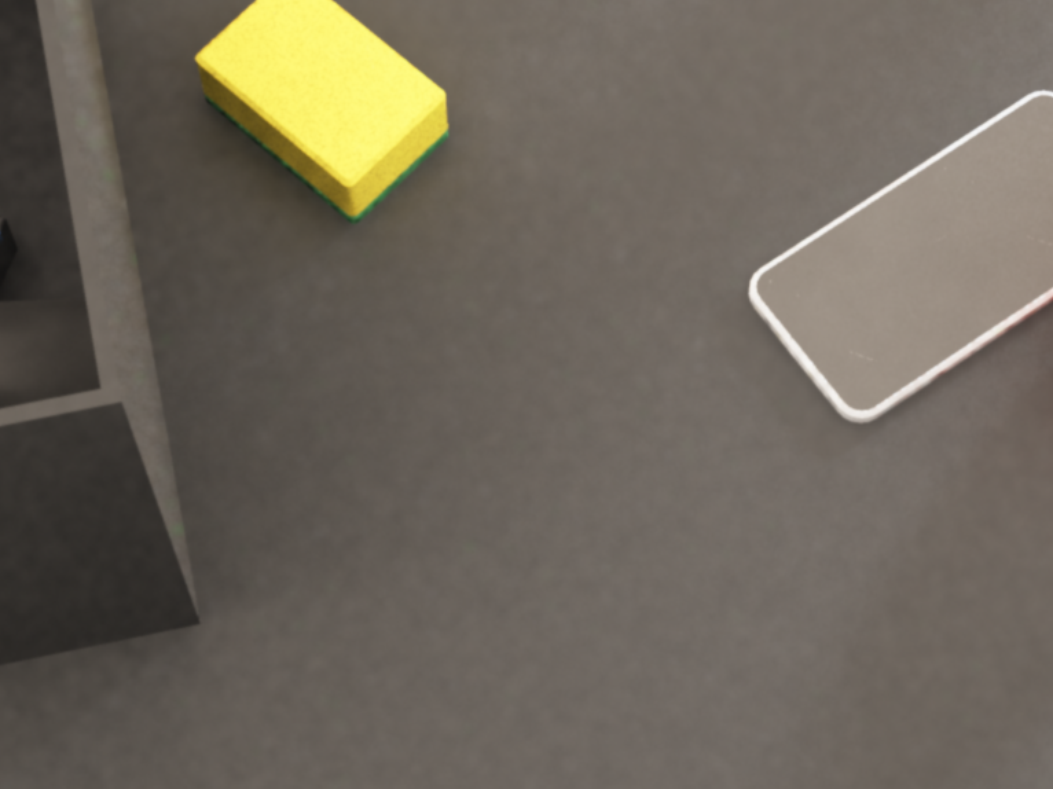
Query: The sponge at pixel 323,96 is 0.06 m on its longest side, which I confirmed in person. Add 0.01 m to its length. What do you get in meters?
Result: 0.07 m
